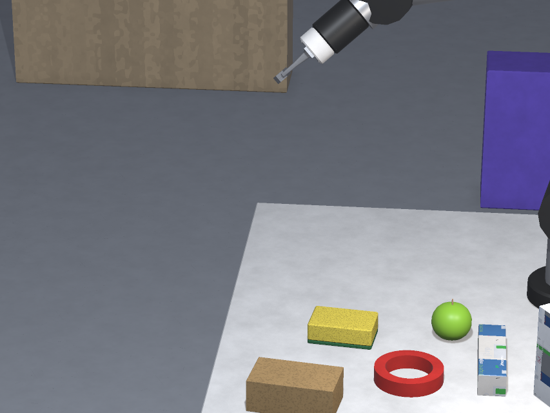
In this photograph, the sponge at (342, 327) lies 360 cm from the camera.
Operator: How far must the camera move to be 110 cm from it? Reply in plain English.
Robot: It works out to 250 cm.
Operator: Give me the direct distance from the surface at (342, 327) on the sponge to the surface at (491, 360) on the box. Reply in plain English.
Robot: From the surface at (342, 327) on the sponge to the surface at (491, 360) on the box it is 30 cm.
